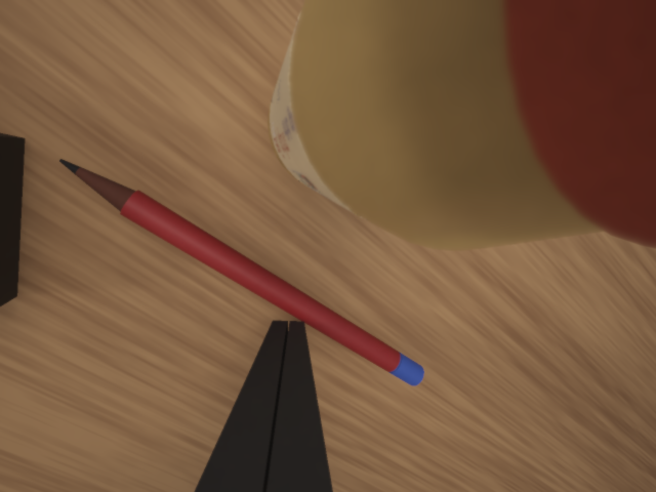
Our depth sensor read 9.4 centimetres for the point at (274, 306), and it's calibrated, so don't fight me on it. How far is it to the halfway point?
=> 4.7 centimetres
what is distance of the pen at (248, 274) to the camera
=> 8.3 centimetres
